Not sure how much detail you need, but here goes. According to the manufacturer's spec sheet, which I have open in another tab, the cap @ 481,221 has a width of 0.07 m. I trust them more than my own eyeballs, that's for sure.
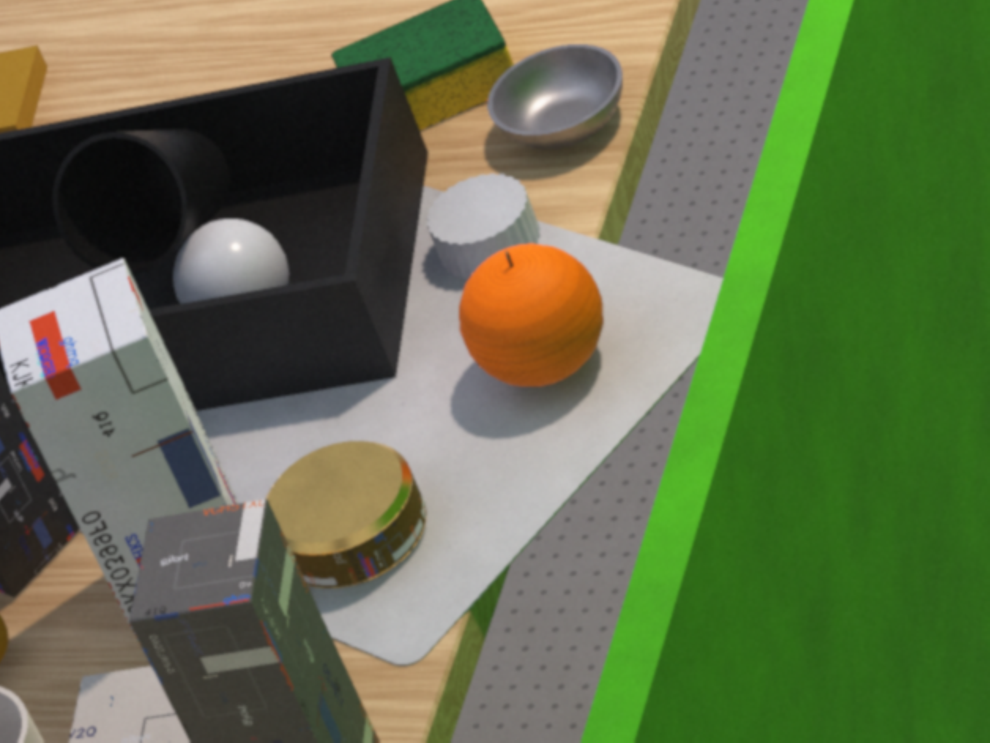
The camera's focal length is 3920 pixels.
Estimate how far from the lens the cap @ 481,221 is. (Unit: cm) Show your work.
Physical span ~ 7.0 cm (given)
Edges: (436, 244), (527, 197)
Apparent span = sqrt((527 - 436)**2 + (244 - 197)**2) = 102 px
Distance from the camera = focal length * physical span / apparent span = 3920 * 7.0 / 102 = 269.0 cm
